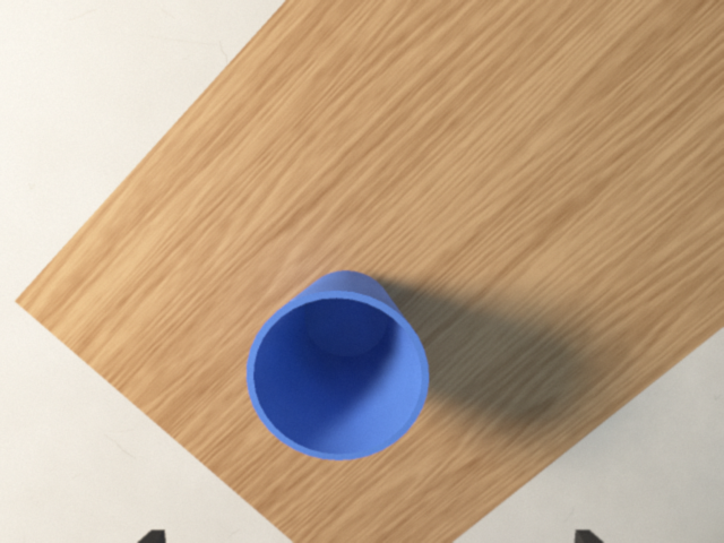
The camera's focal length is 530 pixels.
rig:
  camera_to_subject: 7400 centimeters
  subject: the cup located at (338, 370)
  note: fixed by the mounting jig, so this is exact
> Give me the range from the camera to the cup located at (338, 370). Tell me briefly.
It looks closer to 29.2 centimeters, so I'd double-check that 7400 centimeters.
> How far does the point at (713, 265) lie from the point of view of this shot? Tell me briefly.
About 29.6 centimeters.
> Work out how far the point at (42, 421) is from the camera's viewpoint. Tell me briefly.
It's about 32.4 centimeters away.
